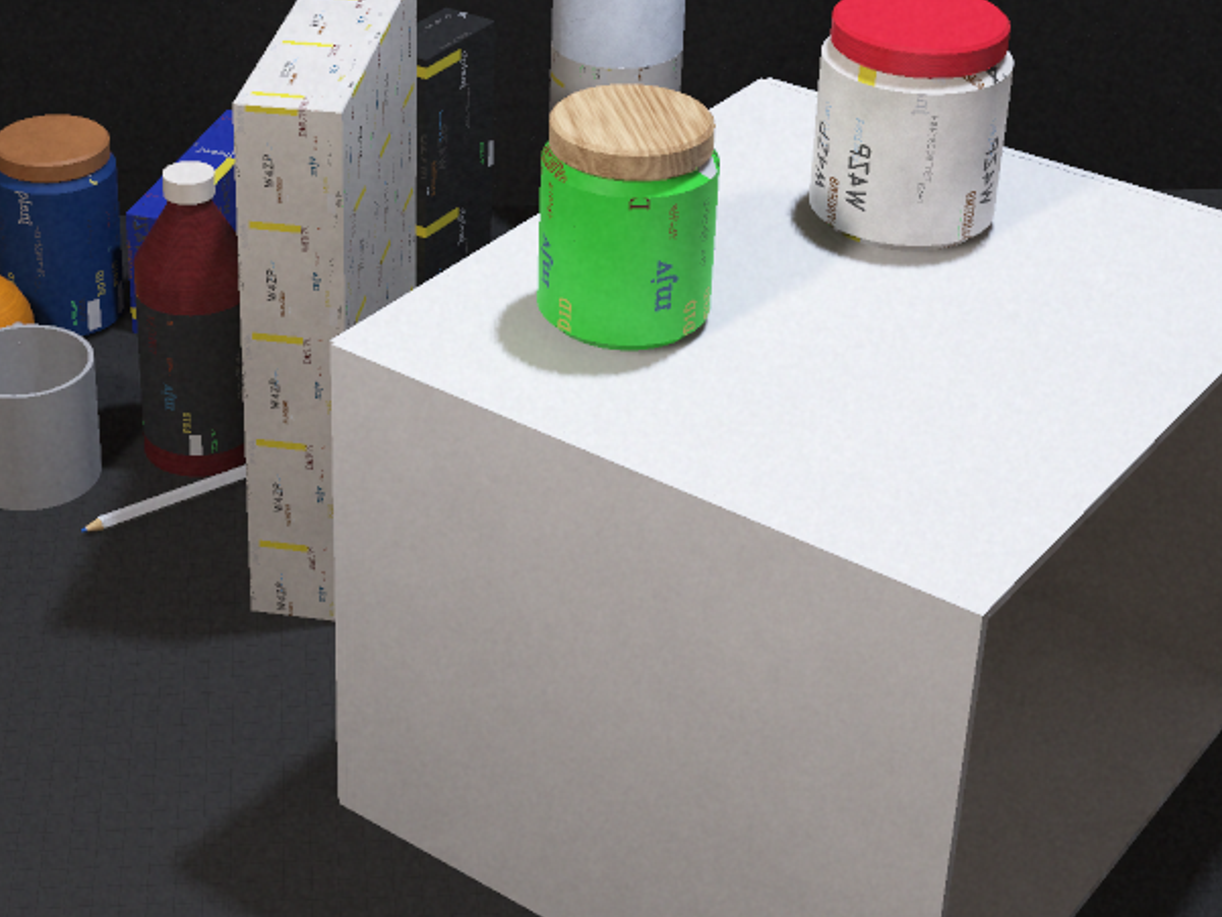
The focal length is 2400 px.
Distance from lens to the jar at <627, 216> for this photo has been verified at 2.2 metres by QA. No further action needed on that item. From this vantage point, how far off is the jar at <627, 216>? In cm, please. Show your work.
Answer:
Distance from the camera ≈ 220.0 cm (given)
So the depth is 220.0 cm.
